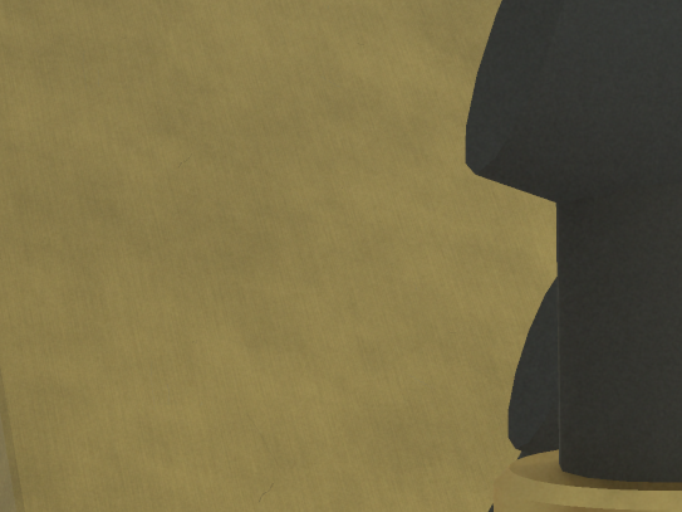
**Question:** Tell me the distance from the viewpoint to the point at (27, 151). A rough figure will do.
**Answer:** Approx. 116cm

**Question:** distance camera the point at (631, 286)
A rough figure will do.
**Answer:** Approx. 56cm

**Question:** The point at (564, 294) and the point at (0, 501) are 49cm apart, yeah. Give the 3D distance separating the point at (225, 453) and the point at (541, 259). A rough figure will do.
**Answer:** Approx. 21cm

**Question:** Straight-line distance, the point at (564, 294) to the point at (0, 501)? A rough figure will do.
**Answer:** 49cm

